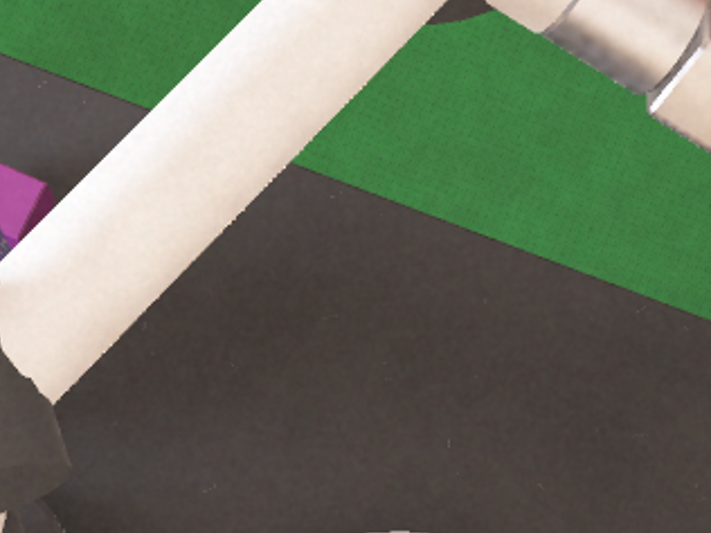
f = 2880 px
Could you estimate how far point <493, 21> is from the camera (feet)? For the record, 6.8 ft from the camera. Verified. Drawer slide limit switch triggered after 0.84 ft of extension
6.8
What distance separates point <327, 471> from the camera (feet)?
4.4
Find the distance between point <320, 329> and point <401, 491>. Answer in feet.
0.3
